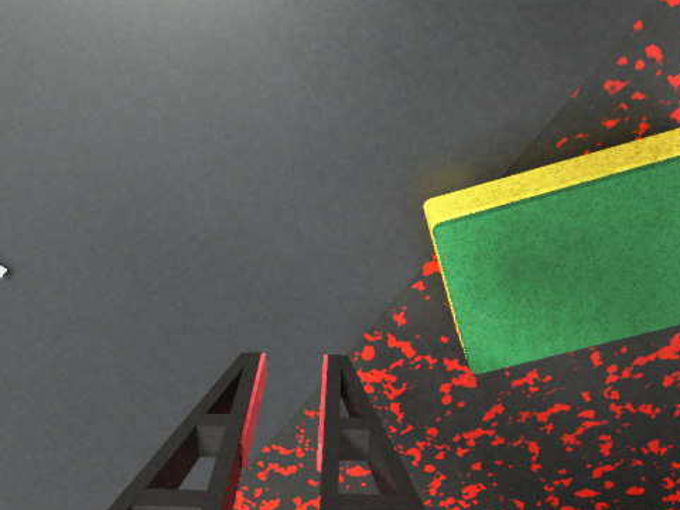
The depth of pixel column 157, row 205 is 21.2 cm.
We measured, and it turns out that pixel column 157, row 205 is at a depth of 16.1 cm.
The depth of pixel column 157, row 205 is 16.1 cm.
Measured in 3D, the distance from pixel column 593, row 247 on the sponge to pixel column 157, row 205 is 13 cm.
